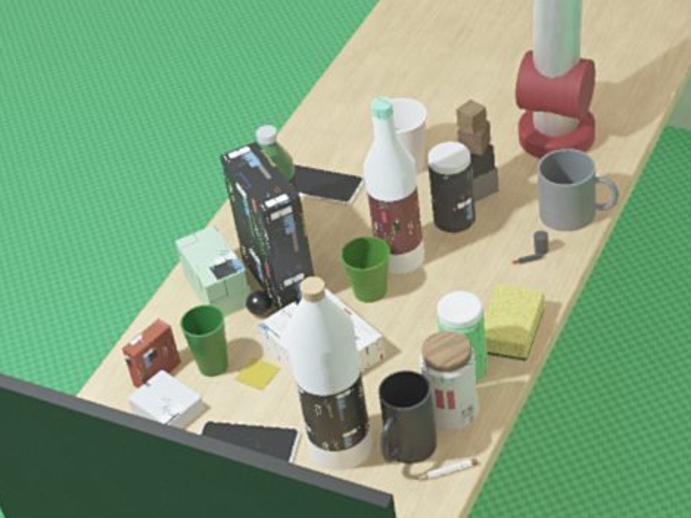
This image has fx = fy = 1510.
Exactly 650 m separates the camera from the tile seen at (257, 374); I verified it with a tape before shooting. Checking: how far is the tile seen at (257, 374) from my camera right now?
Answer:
That 650 m doesn't fit this picture. I'd estimate 2.21 m.
